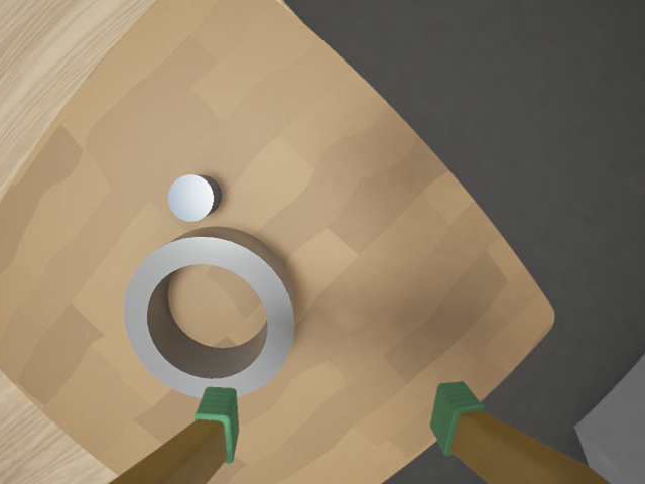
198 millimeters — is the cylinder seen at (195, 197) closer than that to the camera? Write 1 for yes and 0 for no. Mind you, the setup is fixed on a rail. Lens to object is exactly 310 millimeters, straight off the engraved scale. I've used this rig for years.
0
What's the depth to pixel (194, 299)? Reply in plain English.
370 millimeters from the camera.
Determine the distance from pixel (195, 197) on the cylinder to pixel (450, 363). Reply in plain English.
Straight line: 323 millimeters.
